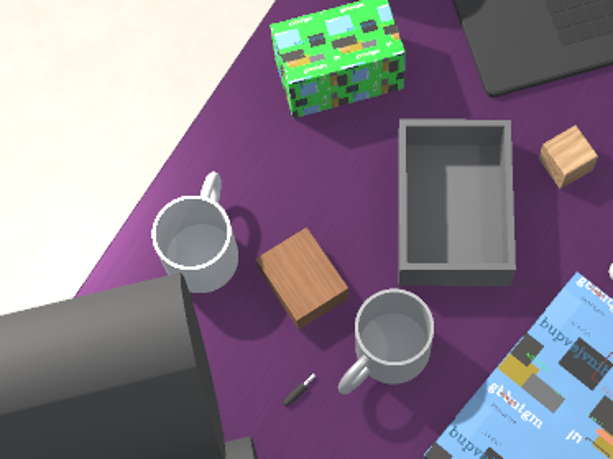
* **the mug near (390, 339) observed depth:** 126.9 centimeters
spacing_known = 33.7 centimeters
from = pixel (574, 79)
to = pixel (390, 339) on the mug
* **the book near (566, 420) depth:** 122.4 centimeters
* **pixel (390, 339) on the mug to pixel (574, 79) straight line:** 33.7 centimeters
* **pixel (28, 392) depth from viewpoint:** 69.8 centimeters
